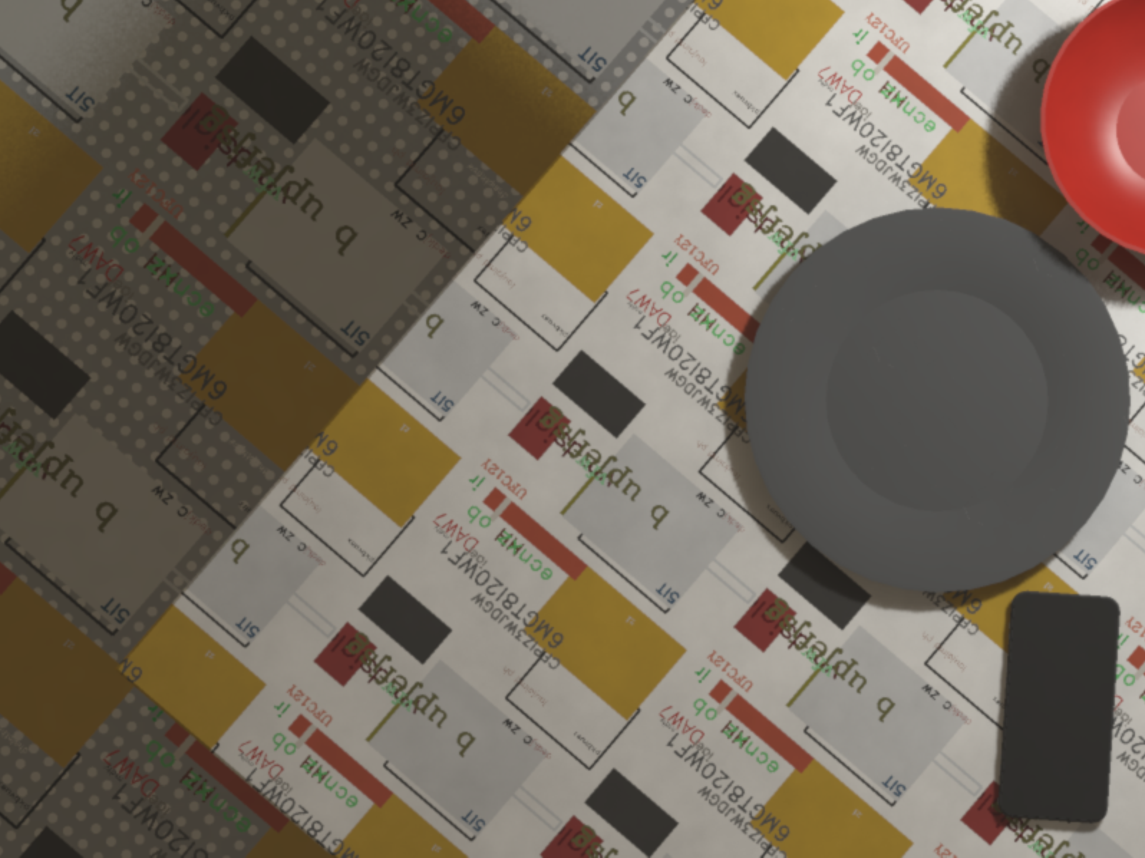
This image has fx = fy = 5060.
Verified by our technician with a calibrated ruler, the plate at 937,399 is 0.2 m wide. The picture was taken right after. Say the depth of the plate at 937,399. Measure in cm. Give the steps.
Physical size = 20.0 cm, as given
Edges: (802, 264), (1072, 534)
Size in pixels = √((1072 - 802)² + (534 - 264)²) = 382 px
Distance from the camera = focal length · physical size / size in pixels = 5060 · 20.0 / 382 = 264.9 cm
